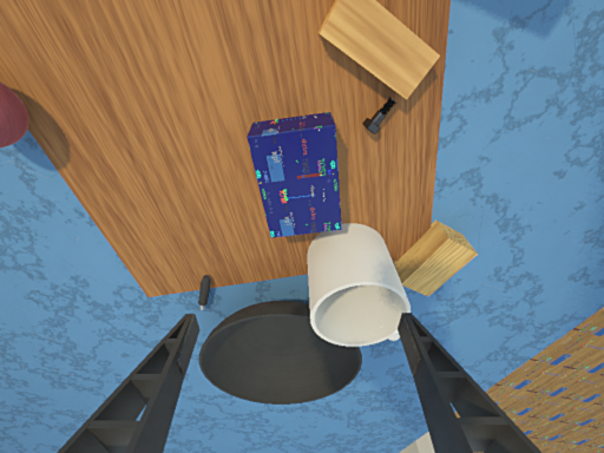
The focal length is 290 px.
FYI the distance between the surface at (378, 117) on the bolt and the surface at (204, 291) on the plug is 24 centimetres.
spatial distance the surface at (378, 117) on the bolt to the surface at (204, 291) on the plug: 24 centimetres
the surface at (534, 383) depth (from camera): 199.4 centimetres
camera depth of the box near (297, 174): 21.1 centimetres
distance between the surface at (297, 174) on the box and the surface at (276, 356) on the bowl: 27.9 centimetres
